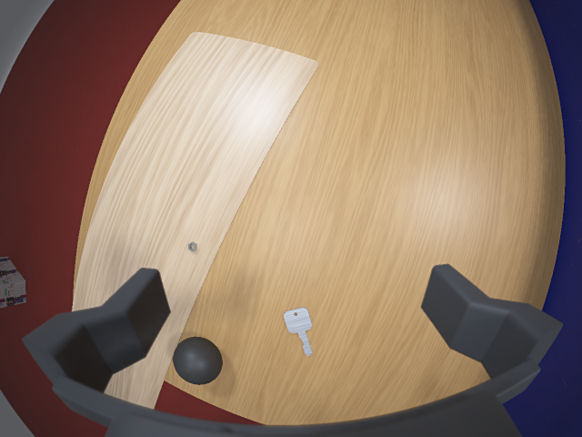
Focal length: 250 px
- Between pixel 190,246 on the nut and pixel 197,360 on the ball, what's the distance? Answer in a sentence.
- A string stretched from pixel 190,246 on the nut to pixel 197,360 on the ball would measure 4.9 inches.
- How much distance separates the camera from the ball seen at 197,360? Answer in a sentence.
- Measured from the camera, the ball seen at 197,360 is 8.2 inches away.
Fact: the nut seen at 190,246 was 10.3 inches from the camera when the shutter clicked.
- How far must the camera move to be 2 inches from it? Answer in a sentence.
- That comes to 8.3 inches.
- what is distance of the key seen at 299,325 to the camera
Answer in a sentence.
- The camera sees the key seen at 299,325 at a depth of 9.7 inches.
